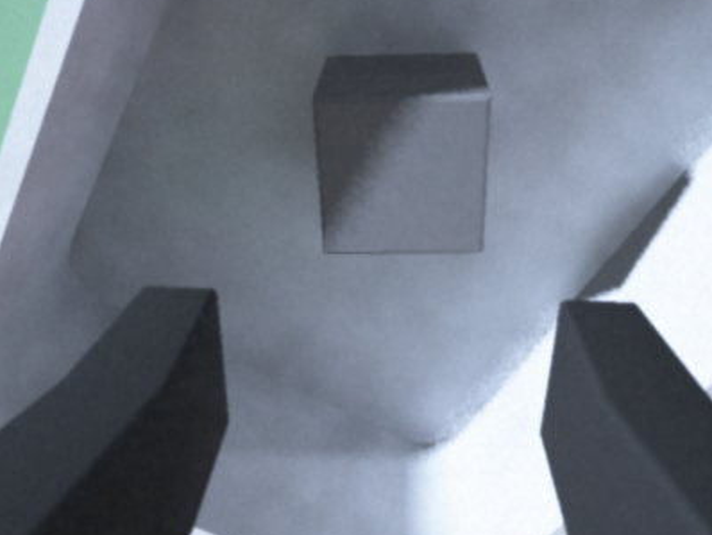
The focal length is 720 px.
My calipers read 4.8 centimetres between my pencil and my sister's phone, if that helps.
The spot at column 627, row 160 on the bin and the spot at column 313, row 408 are 13.1 centimetres apart.
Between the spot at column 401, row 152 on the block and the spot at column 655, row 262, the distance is 8.3 centimetres.
